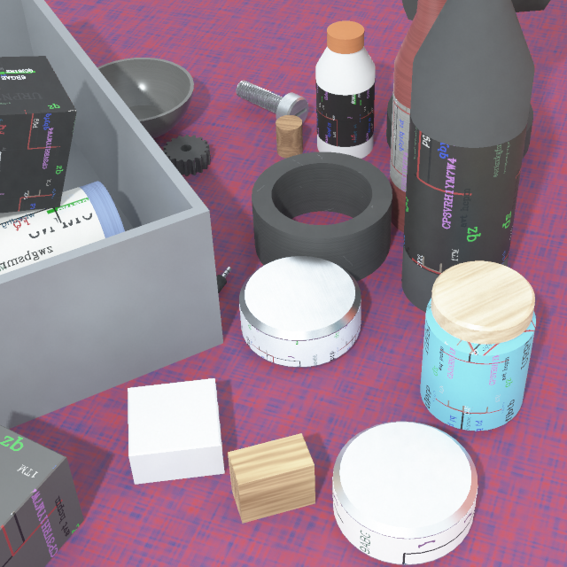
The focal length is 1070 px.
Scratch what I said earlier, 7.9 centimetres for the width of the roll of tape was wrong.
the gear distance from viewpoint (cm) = 90.1
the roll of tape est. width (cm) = 10.5
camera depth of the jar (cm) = 64
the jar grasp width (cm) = 6.6
